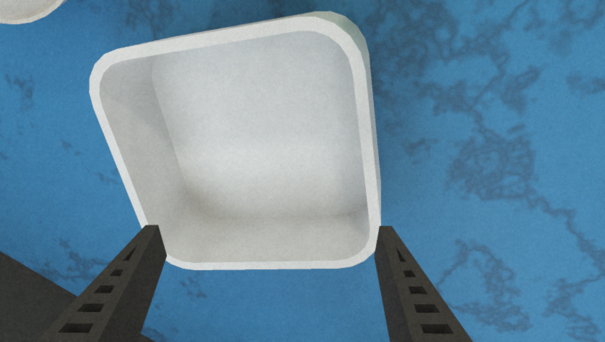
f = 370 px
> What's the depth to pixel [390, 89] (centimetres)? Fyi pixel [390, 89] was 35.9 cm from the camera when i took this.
35.9 cm.
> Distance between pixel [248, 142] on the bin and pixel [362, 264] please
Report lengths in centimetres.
About 20.1 cm.
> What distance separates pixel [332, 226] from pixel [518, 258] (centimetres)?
About 20.8 cm.
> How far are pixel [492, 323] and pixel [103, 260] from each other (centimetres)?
About 52.7 cm.
